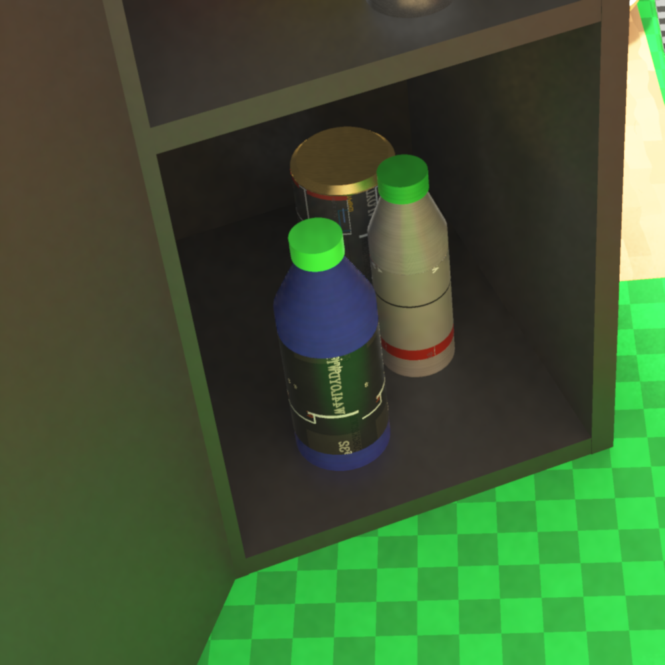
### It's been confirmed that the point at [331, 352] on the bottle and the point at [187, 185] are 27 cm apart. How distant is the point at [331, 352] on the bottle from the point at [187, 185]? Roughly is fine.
27 cm

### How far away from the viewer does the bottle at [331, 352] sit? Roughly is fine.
95 cm

